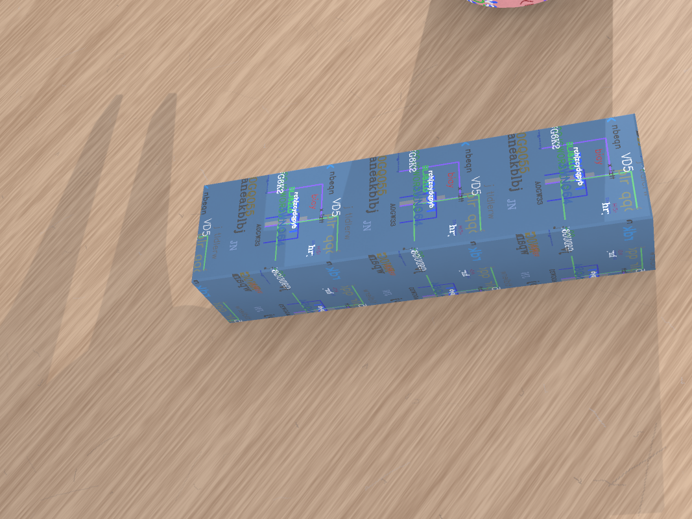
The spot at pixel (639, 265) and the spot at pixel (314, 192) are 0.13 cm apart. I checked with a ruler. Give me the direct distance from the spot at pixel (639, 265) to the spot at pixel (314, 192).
About 0.13 m, going by the photo. Is 0.13 cm a typo?

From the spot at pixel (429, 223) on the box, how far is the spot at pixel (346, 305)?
0.057 m.

